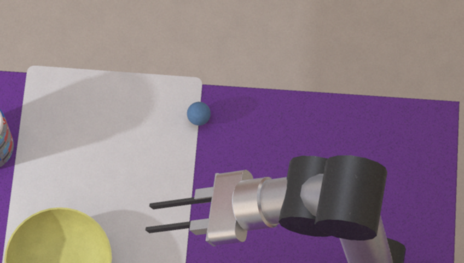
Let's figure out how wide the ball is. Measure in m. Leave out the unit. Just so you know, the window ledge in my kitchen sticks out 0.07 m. 0.04
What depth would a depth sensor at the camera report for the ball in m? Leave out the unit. 2.93
